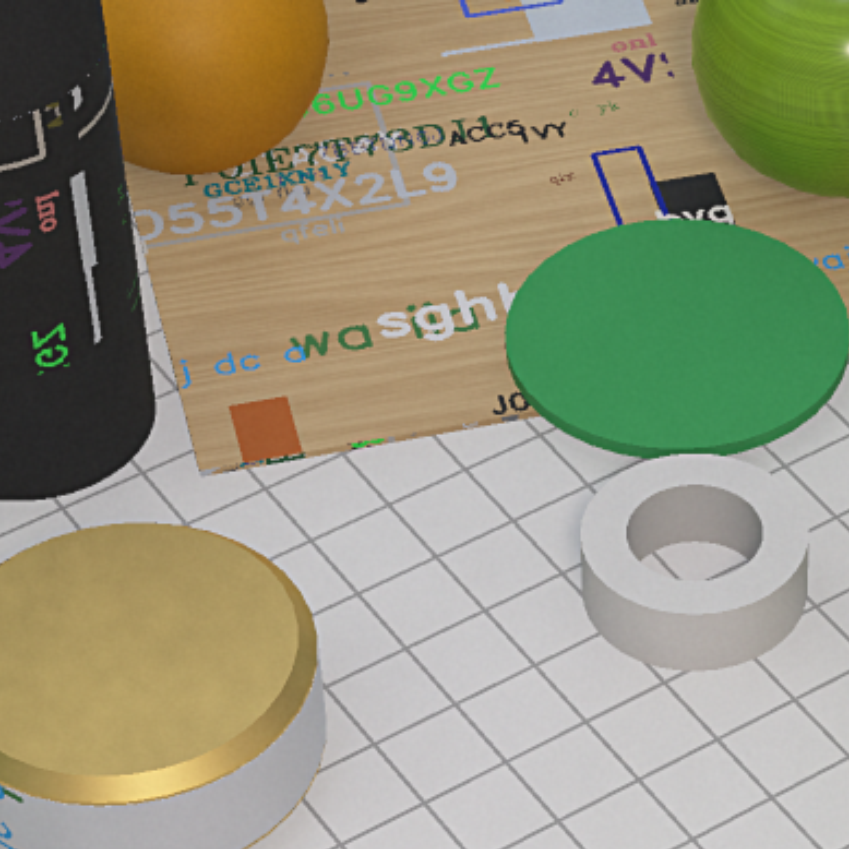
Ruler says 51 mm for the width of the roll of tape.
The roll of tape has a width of 51 mm.
